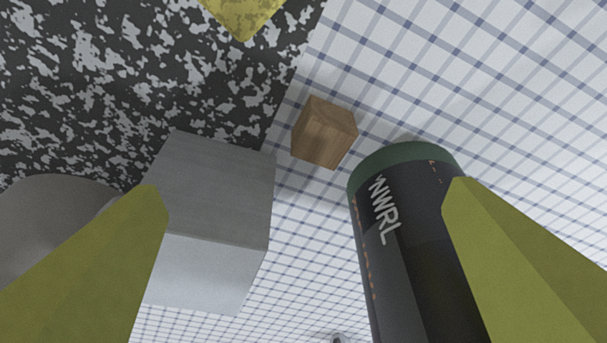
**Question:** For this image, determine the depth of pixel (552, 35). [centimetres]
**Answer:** 11.3 cm

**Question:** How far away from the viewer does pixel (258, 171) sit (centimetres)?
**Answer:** 13.3 cm

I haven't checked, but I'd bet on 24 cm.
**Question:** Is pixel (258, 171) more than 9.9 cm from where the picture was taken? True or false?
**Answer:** True

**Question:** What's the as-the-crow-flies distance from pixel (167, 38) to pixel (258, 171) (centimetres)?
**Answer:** 6.3 cm

